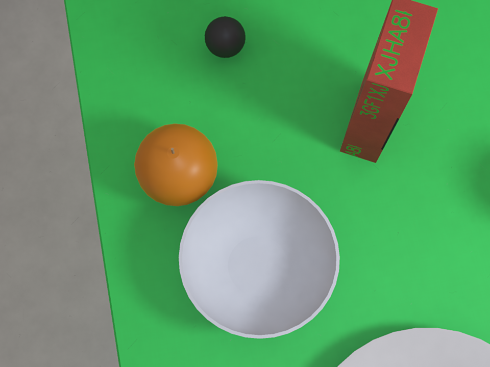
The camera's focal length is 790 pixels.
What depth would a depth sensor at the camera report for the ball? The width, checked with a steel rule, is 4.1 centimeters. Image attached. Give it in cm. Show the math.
Real span = 4.1 cm (your figure)
Opposite edges: (204, 37), (245, 37)
Apparent span = 245 − 204 = 41 px
Depth = focal length × real span ÷ apparent span = 790 × 4.1 ÷ 41 = 79.0 cm
